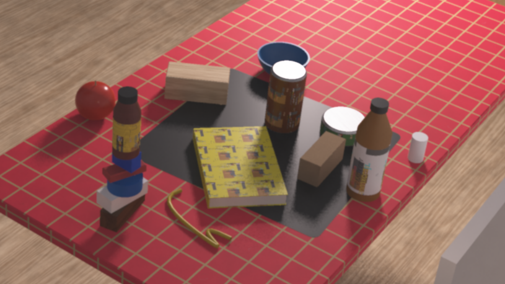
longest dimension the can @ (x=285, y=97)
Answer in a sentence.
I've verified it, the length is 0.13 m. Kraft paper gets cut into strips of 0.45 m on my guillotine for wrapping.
The stated value is 0.13 m.

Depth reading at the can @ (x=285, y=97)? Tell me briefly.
Depth: 1.82 m.

